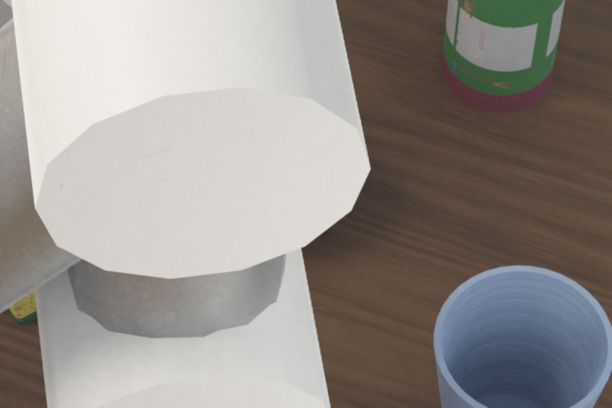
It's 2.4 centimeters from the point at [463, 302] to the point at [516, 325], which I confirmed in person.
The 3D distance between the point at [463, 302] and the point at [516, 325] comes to 2.4 centimeters.
